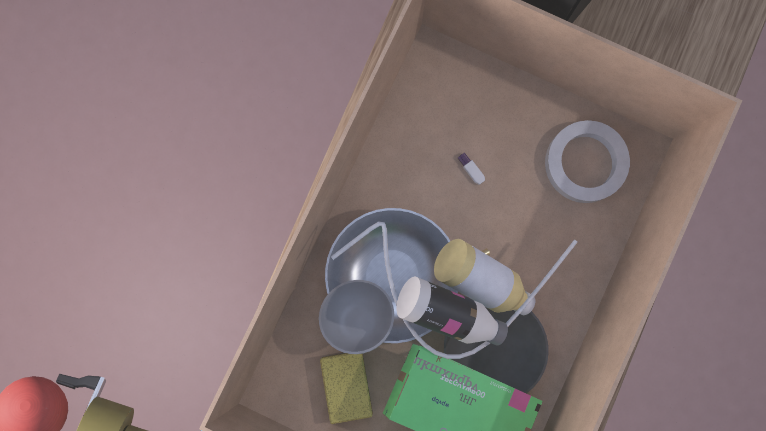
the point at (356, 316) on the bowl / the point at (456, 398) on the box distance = 167mm
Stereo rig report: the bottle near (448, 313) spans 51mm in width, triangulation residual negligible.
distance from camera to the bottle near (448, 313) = 995mm
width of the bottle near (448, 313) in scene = 51mm
